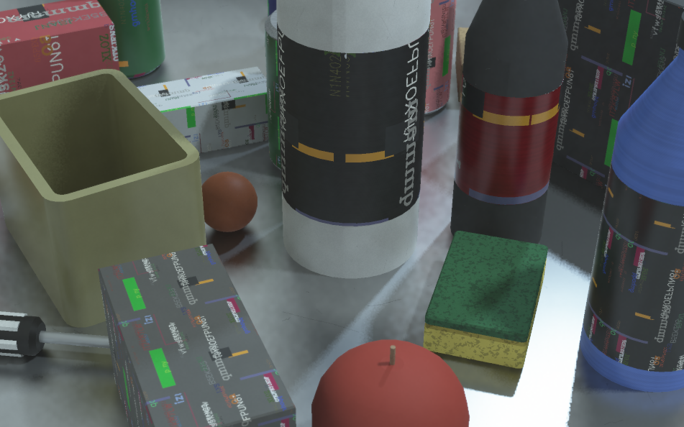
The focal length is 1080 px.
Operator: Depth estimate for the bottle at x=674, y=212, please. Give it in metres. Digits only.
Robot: 0.53
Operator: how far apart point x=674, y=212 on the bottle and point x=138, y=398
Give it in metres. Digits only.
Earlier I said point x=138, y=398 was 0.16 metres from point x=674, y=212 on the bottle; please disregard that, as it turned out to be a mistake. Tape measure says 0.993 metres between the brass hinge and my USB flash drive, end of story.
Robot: 0.271
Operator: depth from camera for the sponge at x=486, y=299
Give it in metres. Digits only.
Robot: 0.618
